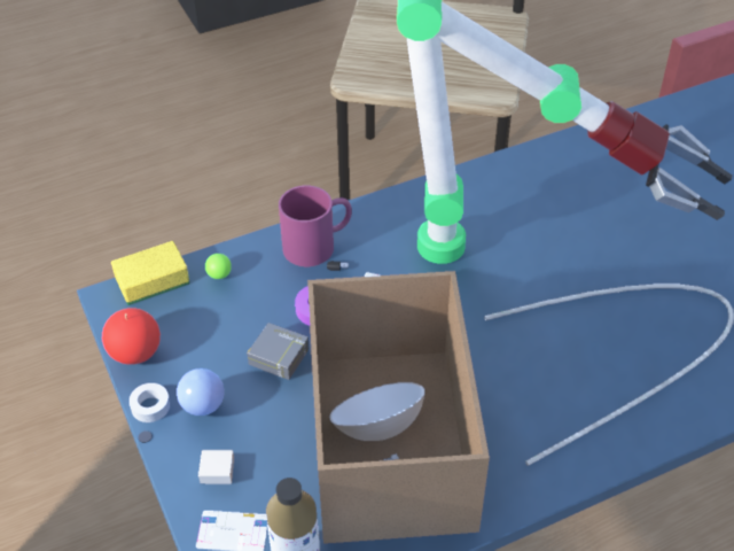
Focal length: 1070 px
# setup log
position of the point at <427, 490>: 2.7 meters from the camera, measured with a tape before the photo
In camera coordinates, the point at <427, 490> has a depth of 2.7 meters.
